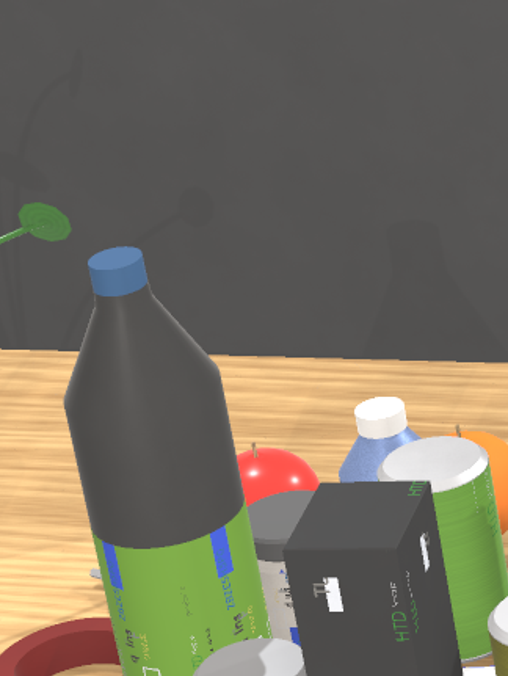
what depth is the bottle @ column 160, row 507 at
6.2 feet
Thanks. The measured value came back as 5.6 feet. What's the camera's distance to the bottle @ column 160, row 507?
5.6 feet
